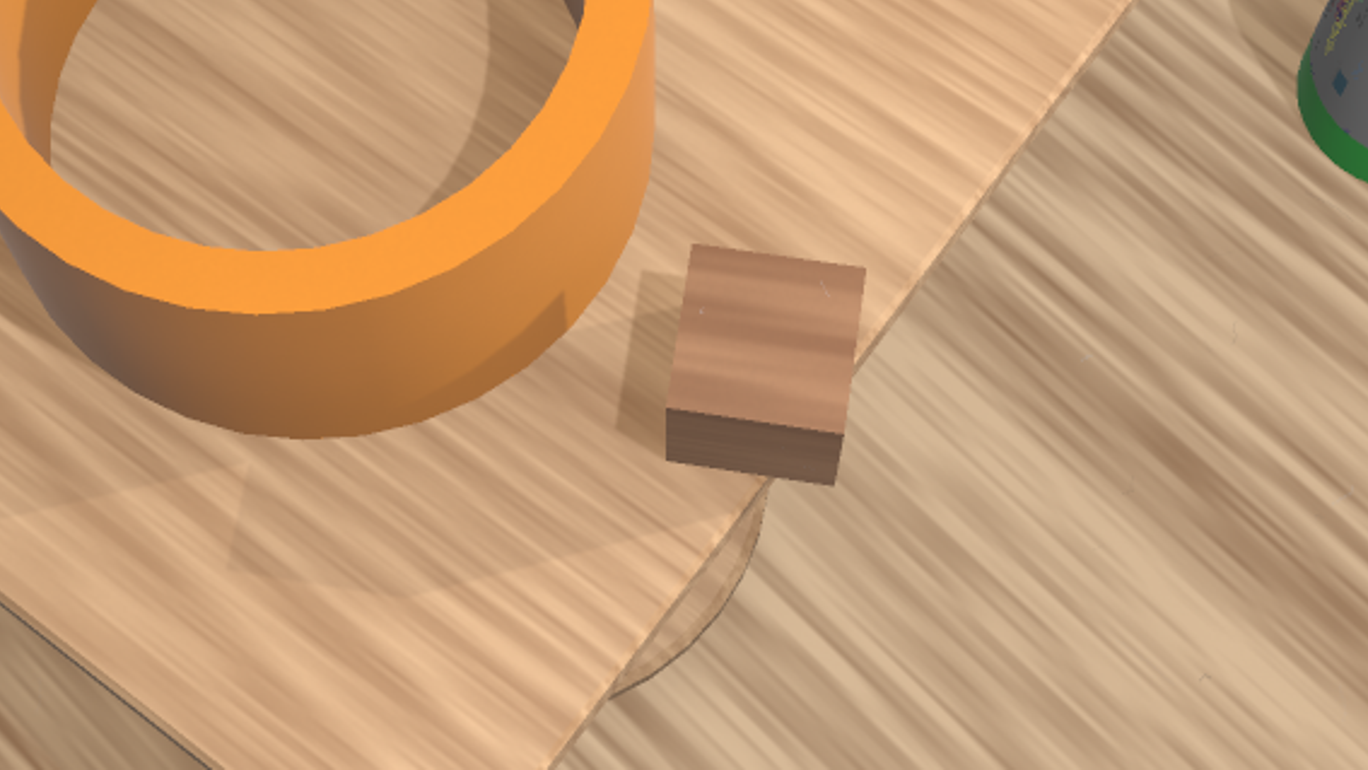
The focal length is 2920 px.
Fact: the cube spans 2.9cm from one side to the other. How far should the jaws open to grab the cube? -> 2.9cm
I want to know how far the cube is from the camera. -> 48.3cm
